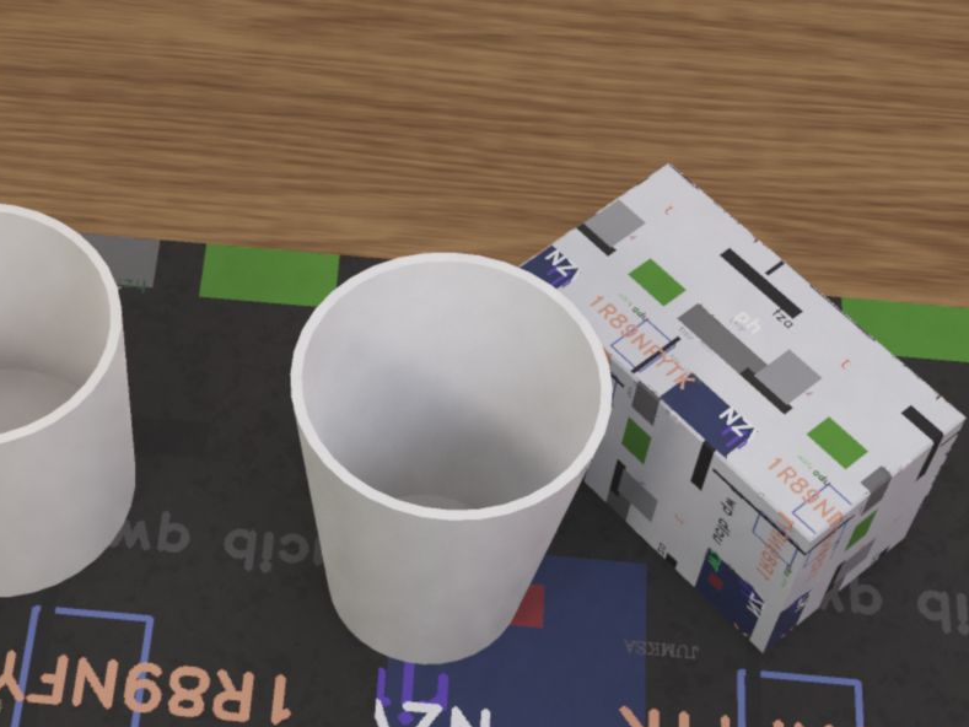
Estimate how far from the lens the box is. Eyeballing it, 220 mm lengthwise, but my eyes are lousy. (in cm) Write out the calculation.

Physical size ≈ 14.4 cm
Opposite edges: (557, 240), (883, 554)
Size in pixels = sqrt((883 - 557)^2 + (554 - 240)^2) = 453 px
Focal length ≈ 2200 px
Distance = focal length * physical size / size in pixels = 2200 * 14.4 / 453 = 69.9 cm
